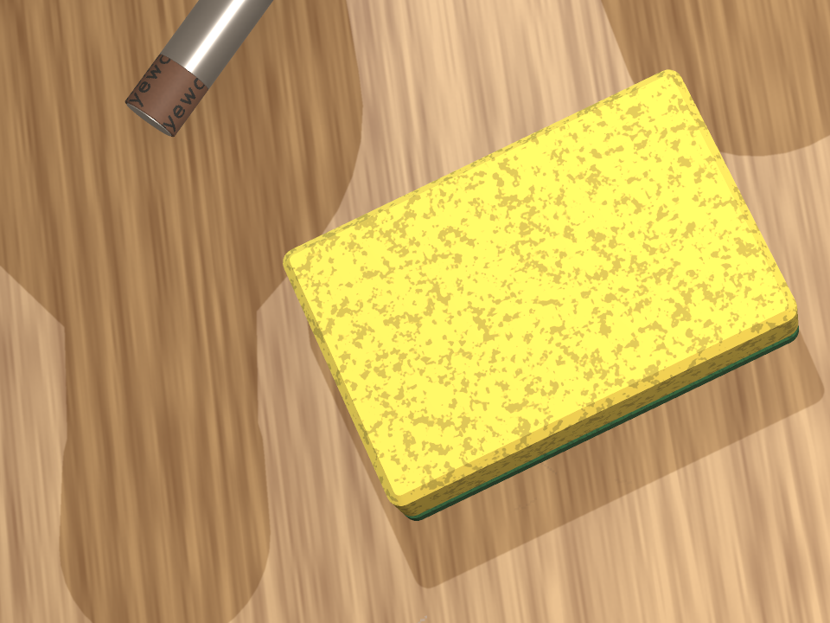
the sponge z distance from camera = 55.6 centimeters
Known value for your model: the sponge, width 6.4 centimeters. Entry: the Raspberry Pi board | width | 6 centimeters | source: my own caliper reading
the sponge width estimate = 6.4 centimeters
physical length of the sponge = 9.4 centimeters
